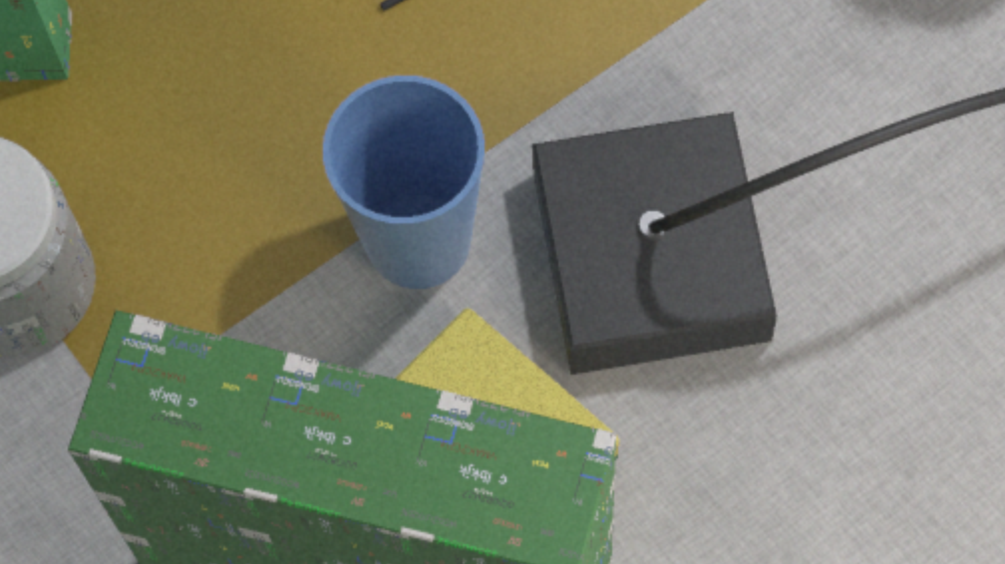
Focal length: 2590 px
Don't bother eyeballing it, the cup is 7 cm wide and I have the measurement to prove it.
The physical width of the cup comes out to 7 cm.
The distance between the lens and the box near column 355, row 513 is 92.3 cm.
